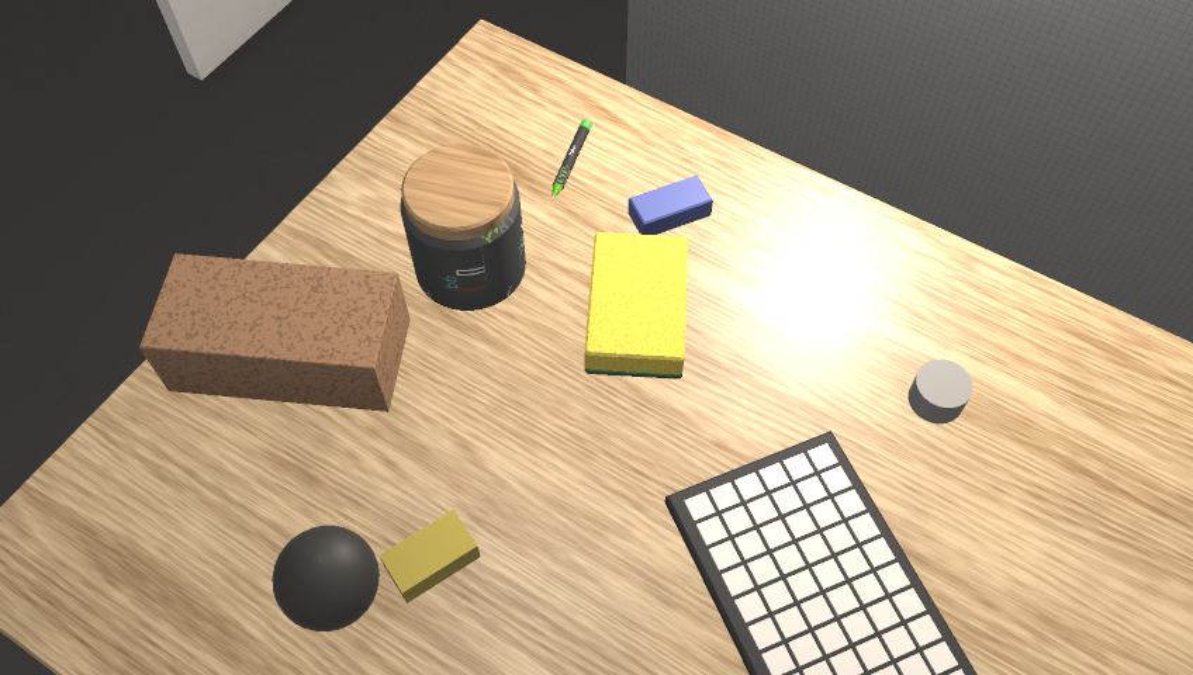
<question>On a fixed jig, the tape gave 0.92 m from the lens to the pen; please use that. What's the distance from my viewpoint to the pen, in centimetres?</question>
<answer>92</answer>
